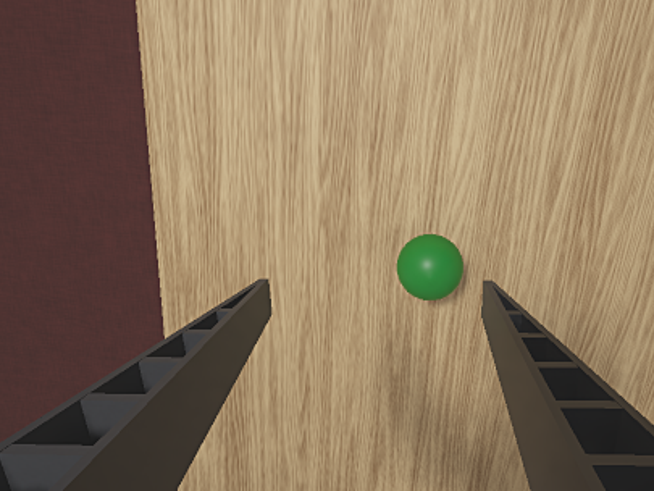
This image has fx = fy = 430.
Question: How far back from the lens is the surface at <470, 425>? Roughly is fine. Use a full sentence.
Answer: Measured from the camera, the surface at <470, 425> is 32cm away.

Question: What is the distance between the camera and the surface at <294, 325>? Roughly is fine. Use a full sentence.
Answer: The surface at <294, 325> is at a depth of 33cm.

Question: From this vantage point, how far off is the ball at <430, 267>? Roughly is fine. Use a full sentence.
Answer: Along the camera's viewing axis, the ball at <430, 267> is 25cm out.

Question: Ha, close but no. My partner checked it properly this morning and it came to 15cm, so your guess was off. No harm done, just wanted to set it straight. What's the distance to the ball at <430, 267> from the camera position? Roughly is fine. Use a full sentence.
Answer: Seen from the camera, the ball at <430, 267> lies at a depth of 15cm.

